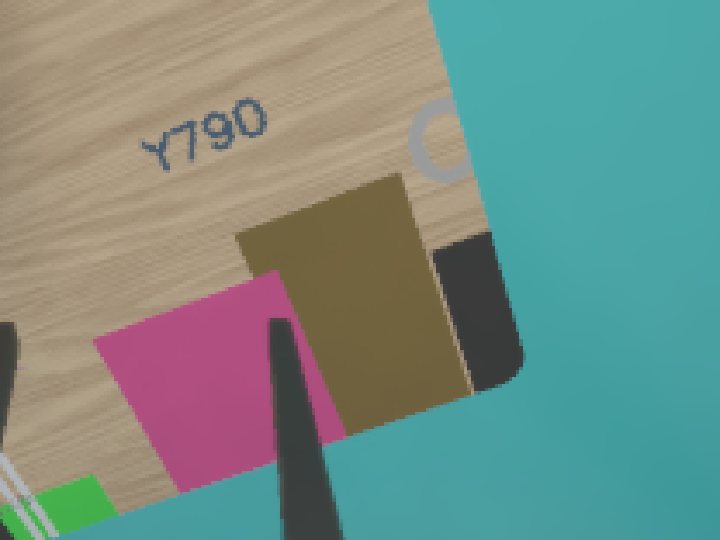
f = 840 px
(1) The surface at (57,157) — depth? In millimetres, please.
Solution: 221 mm
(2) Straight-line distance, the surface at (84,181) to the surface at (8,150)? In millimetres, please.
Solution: 23 mm
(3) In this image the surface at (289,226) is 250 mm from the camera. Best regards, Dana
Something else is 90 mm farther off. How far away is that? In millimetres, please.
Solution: 340 mm
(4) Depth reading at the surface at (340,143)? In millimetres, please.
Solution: 241 mm
